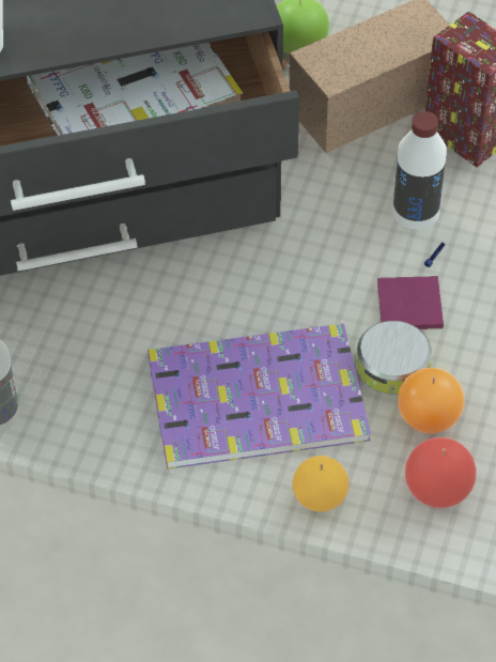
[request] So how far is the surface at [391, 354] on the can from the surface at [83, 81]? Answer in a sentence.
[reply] The distance from the surface at [391, 354] on the can to the surface at [83, 81] is 0.46 meters.
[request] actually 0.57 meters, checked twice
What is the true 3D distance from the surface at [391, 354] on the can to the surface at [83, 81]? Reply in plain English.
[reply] Straight-line distance, the surface at [391, 354] on the can to the surface at [83, 81]: 0.57 meters.
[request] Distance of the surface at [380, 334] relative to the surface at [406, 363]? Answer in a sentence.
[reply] A straight line from the surface at [406, 363] to the surface at [380, 334] would be 0.06 meters long.
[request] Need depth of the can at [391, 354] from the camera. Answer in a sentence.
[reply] In camera coordinates, the can at [391, 354] has a depth of 2.66 meters.
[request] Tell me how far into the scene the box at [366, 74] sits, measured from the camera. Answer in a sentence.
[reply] Measured from the camera, the box at [366, 74] is 2.88 meters away.
